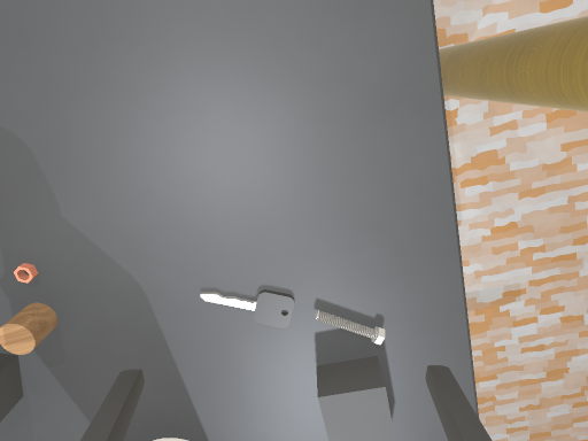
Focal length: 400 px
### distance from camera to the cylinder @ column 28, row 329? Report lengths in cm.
21.9

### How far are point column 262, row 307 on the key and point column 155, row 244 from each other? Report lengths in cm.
7.1

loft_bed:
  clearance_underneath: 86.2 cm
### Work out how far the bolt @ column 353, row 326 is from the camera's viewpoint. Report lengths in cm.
23

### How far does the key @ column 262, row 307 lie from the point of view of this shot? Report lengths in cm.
23.1

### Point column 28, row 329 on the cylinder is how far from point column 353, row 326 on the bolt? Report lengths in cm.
18.2

